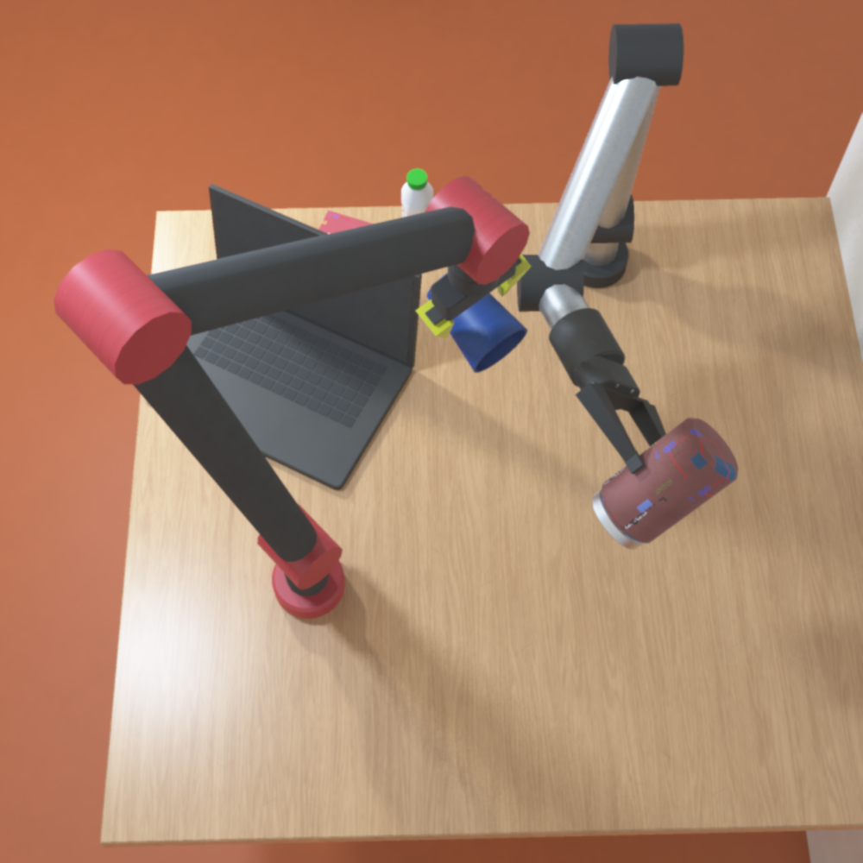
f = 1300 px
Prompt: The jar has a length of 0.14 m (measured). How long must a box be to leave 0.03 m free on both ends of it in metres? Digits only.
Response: 0.2

